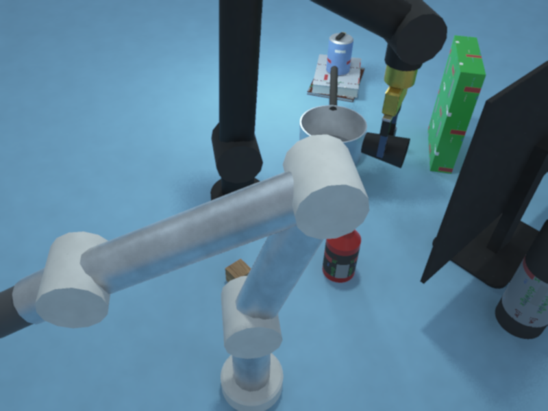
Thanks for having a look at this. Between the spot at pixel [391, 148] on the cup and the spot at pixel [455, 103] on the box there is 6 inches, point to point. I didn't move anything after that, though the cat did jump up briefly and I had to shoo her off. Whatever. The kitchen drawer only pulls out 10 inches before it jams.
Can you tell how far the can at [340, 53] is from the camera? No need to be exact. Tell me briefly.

47 inches.

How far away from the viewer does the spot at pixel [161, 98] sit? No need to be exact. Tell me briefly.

Depth: 48 inches.

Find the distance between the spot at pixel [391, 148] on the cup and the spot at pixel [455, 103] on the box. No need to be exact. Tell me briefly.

I'll go with the given 6 inches.

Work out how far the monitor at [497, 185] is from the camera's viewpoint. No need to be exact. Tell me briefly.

That's 27 inches.

